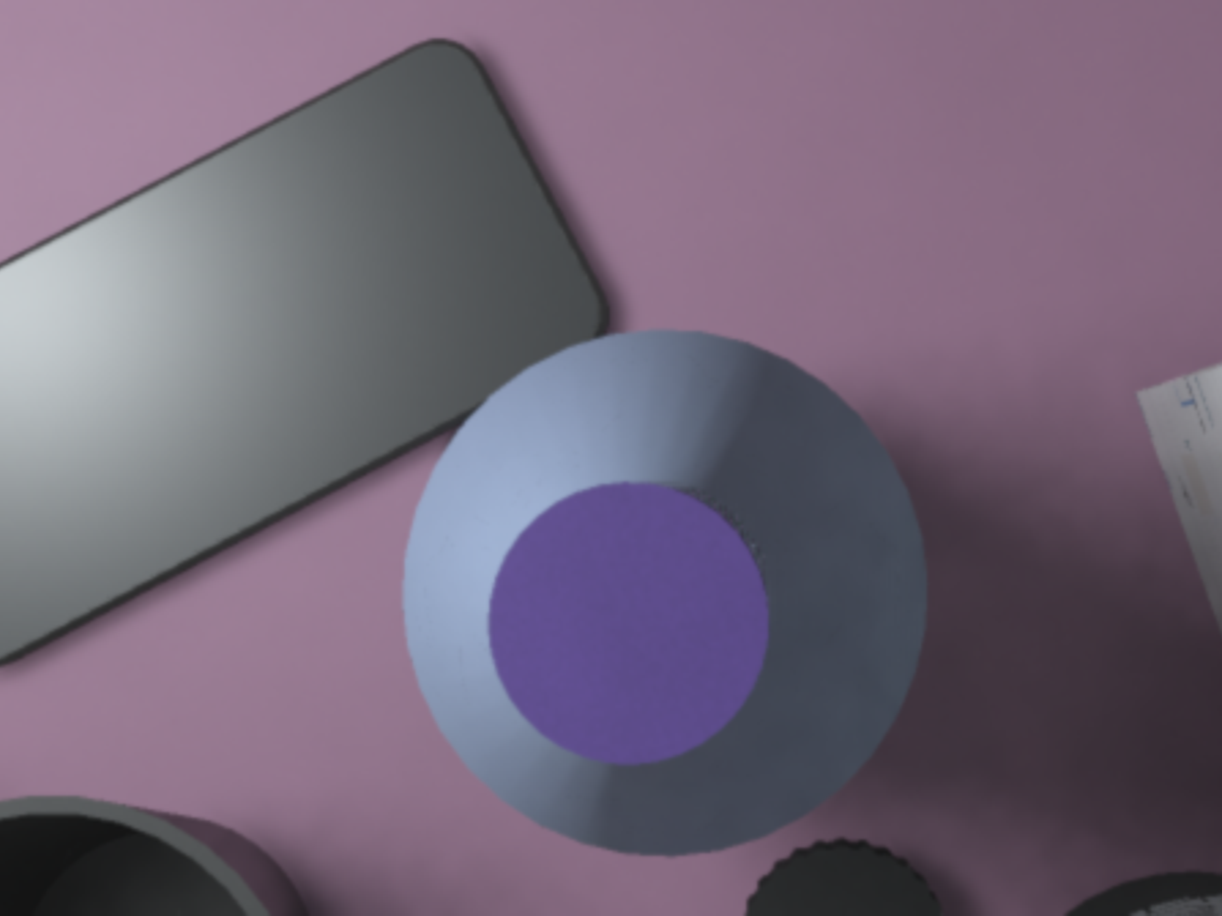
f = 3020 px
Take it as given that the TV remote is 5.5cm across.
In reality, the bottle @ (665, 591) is 7.5cm wide.
